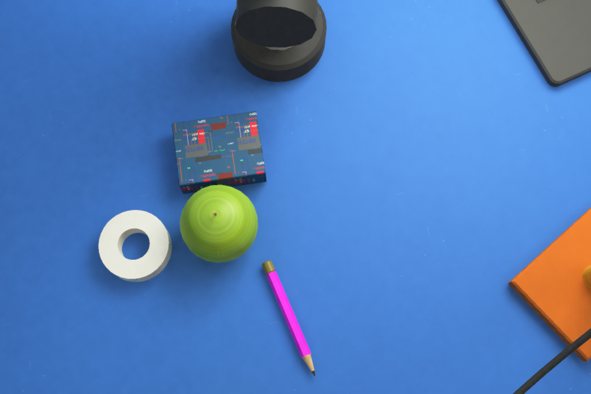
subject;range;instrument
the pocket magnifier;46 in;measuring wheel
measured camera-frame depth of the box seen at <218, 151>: 28.2 in
